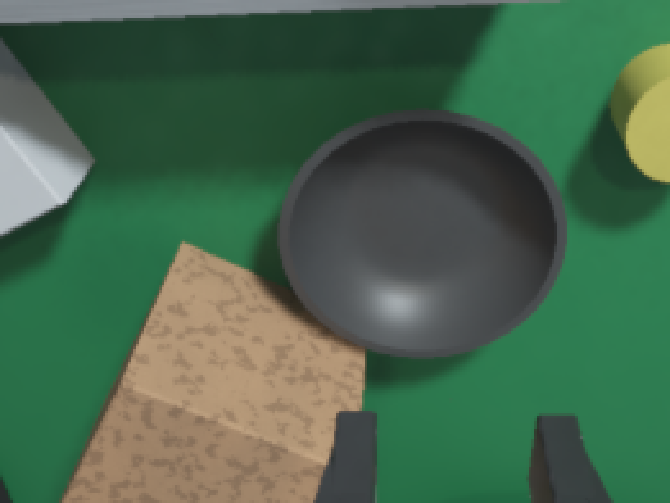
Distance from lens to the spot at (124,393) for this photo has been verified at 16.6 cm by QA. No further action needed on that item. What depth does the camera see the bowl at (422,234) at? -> 20 cm
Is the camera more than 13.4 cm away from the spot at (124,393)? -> yes
